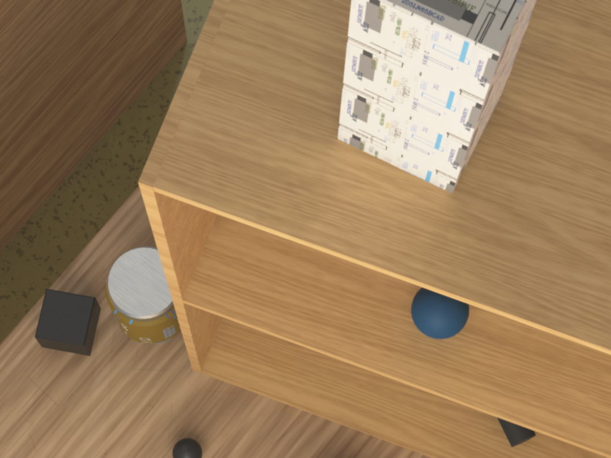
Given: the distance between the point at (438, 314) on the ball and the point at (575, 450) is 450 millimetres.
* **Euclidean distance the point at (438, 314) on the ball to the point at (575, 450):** 450 millimetres
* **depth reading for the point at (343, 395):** 1797 millimetres
